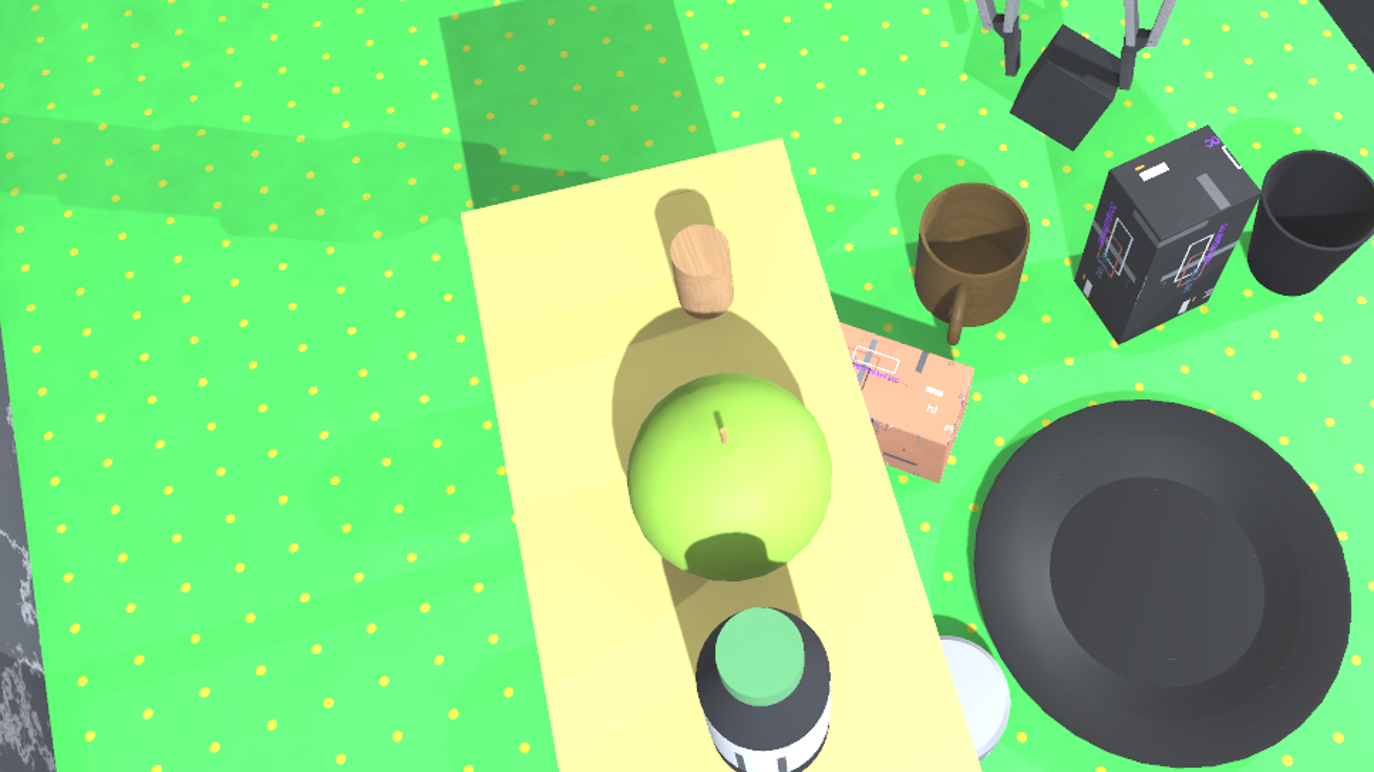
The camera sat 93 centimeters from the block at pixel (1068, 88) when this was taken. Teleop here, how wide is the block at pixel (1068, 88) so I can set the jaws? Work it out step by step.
Depth ≈ 93.0 cm (as stated)
Edge pixels: (1033, 66), (1104, 109)
Span in the image = √((1104 − 1033)² + (109 − 66)²) = 83 px
Focal length ≈ 1450 px
Physical span = depth × span in the image / focal length = 93.0 × 83 / 1450 = 5.3 cm
